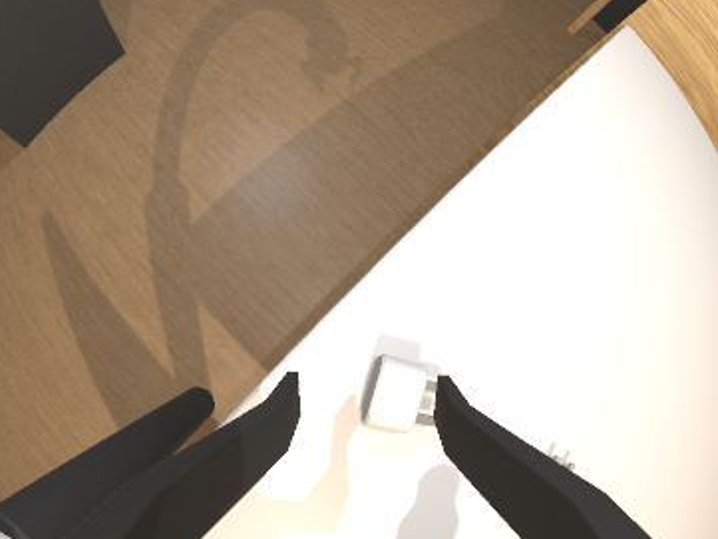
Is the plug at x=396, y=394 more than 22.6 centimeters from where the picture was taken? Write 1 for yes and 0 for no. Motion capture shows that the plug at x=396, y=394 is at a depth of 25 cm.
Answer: 1
